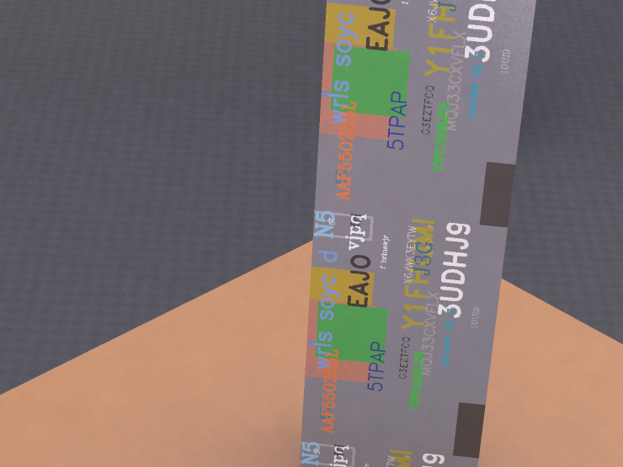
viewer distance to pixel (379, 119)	363 mm
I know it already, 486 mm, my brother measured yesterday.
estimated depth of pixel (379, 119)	486 mm
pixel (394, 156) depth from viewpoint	492 mm
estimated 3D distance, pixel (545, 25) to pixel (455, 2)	2744 mm
